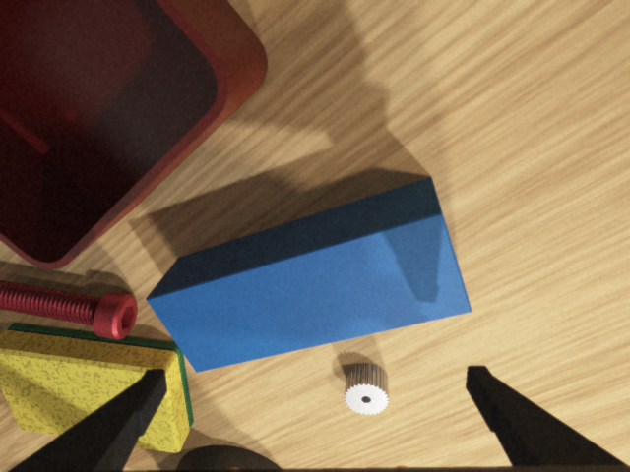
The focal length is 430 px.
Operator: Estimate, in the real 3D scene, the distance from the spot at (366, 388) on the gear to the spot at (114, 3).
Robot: about 213 mm
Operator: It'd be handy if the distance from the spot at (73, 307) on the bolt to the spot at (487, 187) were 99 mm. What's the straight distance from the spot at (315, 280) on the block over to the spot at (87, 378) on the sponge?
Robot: about 161 mm
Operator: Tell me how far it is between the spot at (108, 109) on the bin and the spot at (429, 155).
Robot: about 142 mm
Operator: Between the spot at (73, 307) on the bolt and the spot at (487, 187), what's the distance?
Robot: about 217 mm
